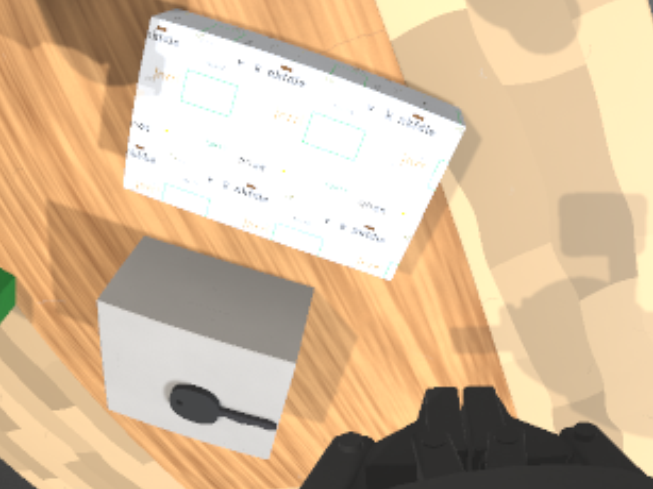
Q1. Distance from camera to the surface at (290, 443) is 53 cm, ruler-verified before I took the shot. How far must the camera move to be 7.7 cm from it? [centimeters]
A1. 45.3 cm

